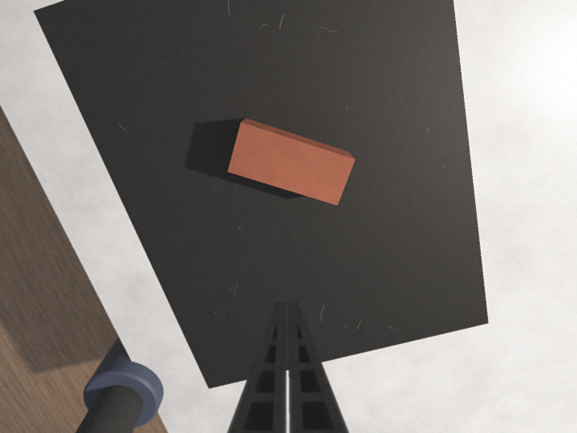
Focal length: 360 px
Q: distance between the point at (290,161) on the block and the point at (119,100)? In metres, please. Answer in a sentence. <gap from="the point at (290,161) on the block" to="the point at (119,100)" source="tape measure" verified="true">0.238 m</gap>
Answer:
The distance from the point at (290,161) on the block to the point at (119,100) is 0.238 m.
